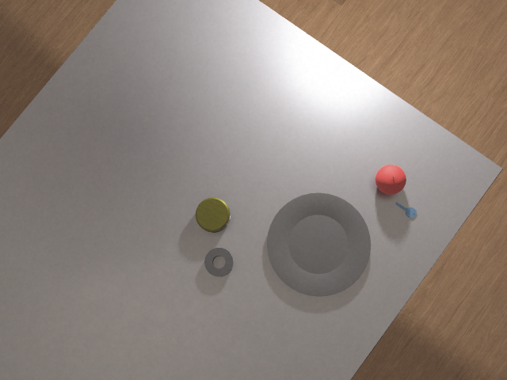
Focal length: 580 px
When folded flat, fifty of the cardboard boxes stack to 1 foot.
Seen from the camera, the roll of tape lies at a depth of 4.7 feet.
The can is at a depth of 4.7 feet.
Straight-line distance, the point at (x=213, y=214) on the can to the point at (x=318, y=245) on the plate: 0.9 feet.
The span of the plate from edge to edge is 0.8 feet.
